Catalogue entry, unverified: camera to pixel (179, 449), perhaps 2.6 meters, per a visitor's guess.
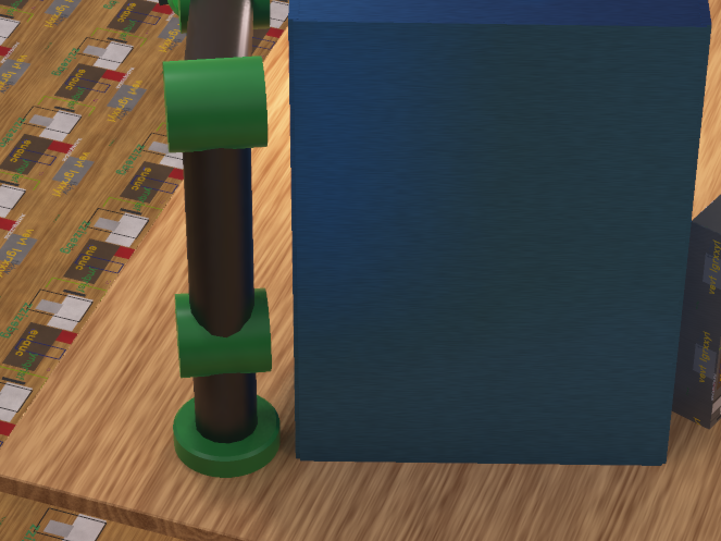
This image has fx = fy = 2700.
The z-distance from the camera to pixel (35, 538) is 4.1 meters.
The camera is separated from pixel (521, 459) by 3.26 meters.
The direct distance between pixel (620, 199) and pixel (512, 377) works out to 0.29 meters.
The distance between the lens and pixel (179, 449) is 3.25 meters.
